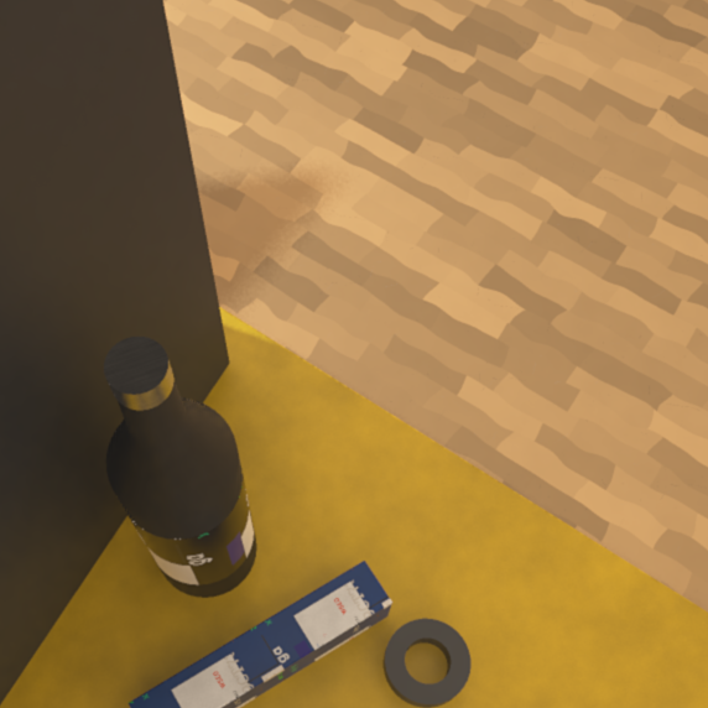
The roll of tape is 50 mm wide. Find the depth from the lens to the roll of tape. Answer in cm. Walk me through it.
Actual size = 5.0 cm (as stated)
Edge pixels: (384, 663), (470, 663)
Size in pixels = 470 - 384 = 86 px
Focal length: about 940 px
Distance from the camera = focal length * actual size / size in pixels = 940 * 5.0 / 86 = 54.7 cm
